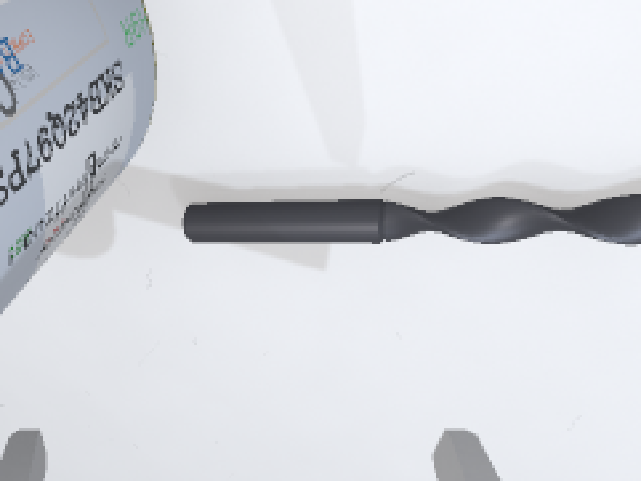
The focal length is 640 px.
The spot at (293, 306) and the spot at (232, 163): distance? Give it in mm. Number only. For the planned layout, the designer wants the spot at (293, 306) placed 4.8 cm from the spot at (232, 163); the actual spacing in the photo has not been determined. 41
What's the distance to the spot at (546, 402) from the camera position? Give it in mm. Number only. 165
